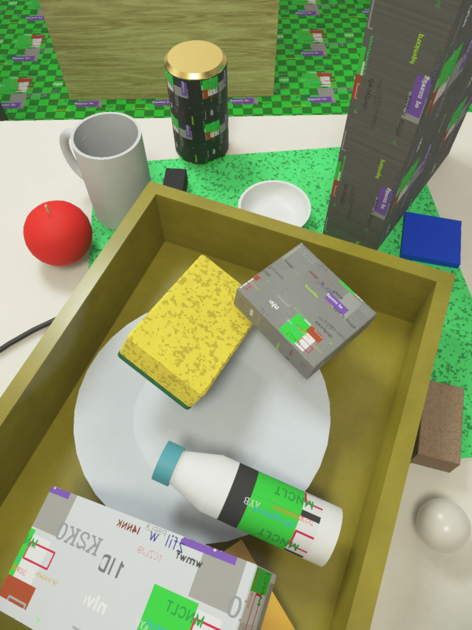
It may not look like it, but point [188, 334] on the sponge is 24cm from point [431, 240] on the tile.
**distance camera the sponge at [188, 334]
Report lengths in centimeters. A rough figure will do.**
33cm

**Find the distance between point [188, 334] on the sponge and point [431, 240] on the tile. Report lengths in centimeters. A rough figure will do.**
24cm

